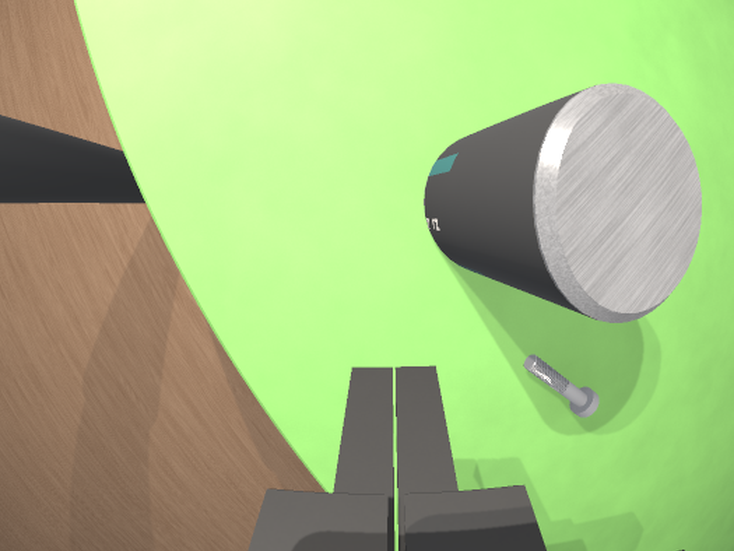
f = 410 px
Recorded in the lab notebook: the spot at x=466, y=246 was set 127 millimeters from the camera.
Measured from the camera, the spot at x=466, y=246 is 127 millimeters away.
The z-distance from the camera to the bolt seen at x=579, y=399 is 178 millimeters.
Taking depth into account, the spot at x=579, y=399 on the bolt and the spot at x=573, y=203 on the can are 143 millimeters apart.
